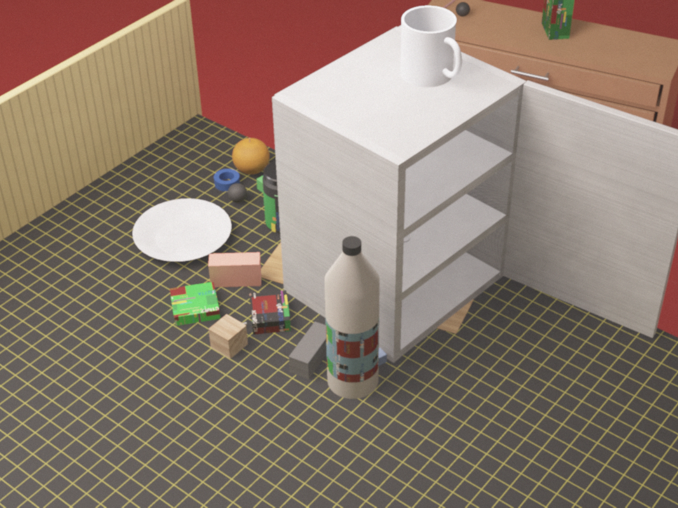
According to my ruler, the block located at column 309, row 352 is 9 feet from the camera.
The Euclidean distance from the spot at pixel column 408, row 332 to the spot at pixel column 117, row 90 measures 4 feet.
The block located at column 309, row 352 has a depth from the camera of 9 feet.
